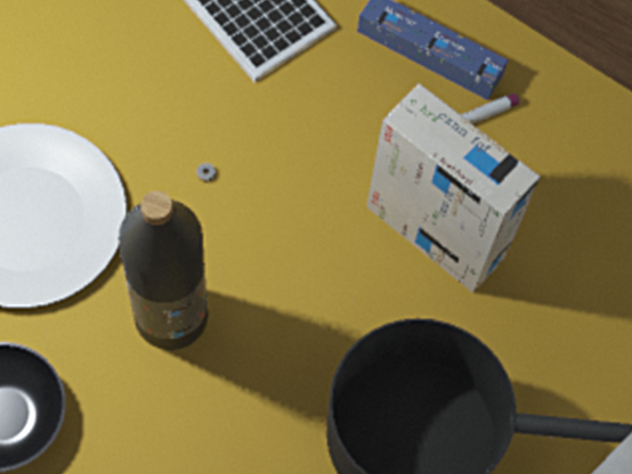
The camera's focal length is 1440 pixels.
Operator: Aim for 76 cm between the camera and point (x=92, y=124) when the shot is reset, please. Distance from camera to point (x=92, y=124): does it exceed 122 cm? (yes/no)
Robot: Yes
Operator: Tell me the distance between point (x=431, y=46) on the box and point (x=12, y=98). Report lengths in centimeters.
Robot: 53 cm
